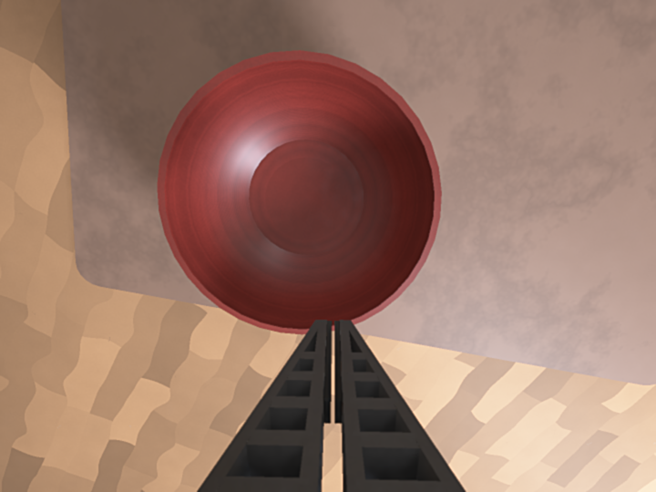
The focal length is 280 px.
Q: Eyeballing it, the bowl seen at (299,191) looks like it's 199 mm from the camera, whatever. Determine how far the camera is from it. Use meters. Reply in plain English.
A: Its depth is about 0.156 m.
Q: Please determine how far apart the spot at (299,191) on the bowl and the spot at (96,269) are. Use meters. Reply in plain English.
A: 0.138 m or so.
